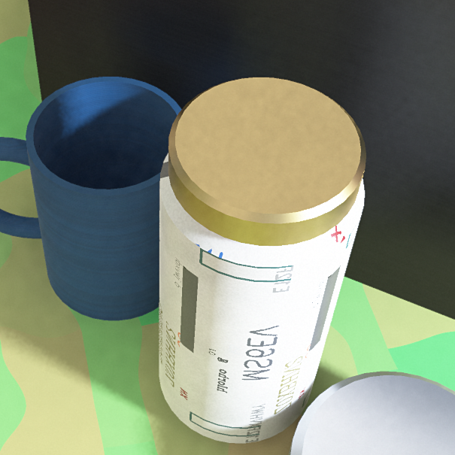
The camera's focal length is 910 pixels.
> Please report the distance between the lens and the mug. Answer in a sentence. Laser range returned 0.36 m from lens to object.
Seen from the camera, the mug lies at a depth of 0.36 m.
